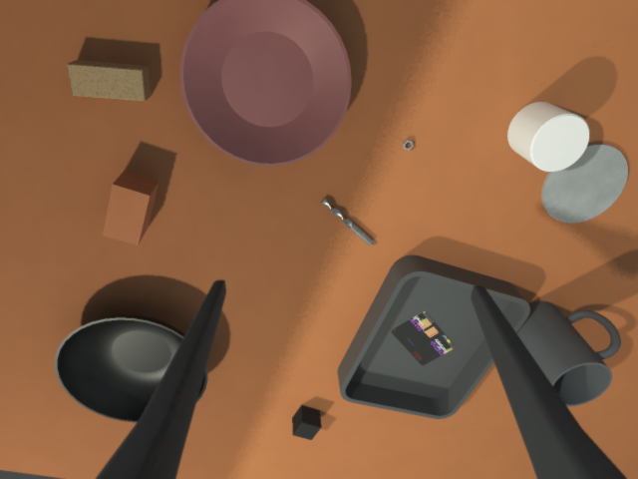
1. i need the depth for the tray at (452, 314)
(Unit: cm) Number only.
57.9
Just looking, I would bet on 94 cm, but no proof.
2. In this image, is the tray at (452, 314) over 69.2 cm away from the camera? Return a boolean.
False
